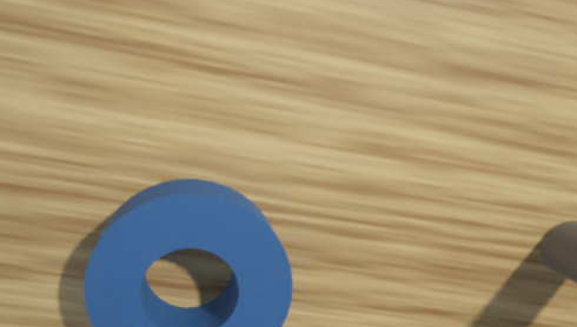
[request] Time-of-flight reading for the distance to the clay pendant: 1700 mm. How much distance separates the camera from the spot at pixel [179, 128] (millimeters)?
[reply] Seen from the camera, the spot at pixel [179, 128] lies at a depth of 144 mm.
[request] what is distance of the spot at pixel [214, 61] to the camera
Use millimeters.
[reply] In camera coordinates, the spot at pixel [214, 61] has a depth of 143 mm.
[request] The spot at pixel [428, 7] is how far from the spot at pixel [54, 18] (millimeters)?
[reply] A straight line from the spot at pixel [54, 18] to the spot at pixel [428, 7] would be 116 mm long.
